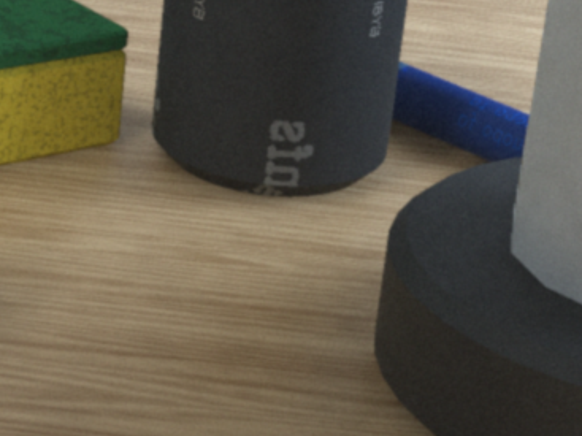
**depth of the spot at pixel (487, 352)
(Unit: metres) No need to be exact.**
0.49 metres

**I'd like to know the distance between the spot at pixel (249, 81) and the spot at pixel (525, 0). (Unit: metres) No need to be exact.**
0.24 metres

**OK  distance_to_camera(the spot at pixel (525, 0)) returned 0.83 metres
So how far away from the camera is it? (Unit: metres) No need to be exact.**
0.83 metres

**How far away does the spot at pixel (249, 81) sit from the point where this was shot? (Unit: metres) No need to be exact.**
0.62 metres

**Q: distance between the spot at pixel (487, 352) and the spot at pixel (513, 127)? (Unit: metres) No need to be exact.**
0.18 metres

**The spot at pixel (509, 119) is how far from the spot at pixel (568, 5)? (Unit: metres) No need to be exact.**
0.17 metres

